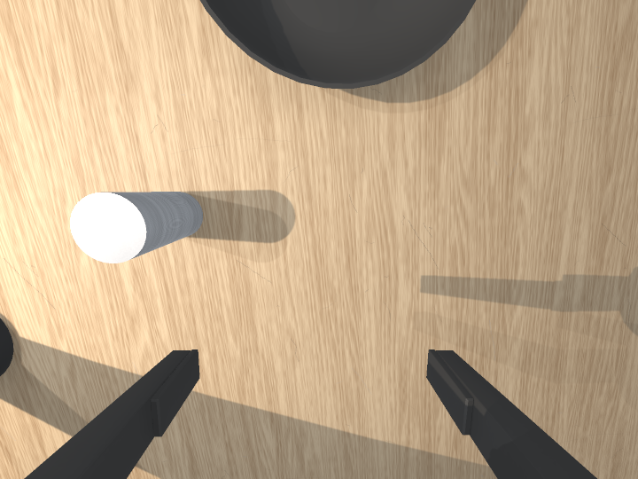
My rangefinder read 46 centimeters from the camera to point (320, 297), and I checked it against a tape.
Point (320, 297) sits 46 centimeters from the camera.
